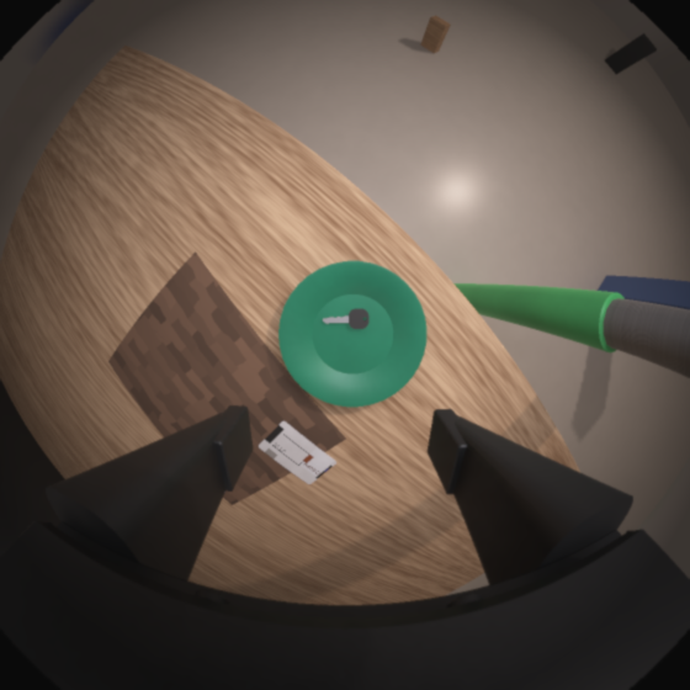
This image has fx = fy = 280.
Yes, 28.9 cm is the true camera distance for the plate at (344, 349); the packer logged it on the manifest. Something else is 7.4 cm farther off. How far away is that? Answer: 36.3 cm
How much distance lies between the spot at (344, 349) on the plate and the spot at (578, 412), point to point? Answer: ~149.8 cm
